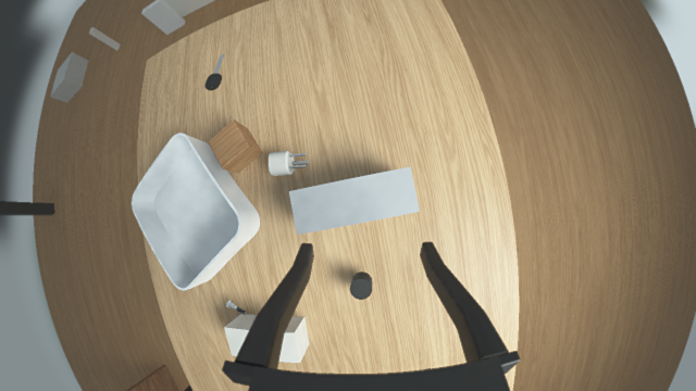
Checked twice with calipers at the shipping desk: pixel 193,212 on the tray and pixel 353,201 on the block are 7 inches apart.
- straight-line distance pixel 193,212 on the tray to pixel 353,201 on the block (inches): 7
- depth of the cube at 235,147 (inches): 8
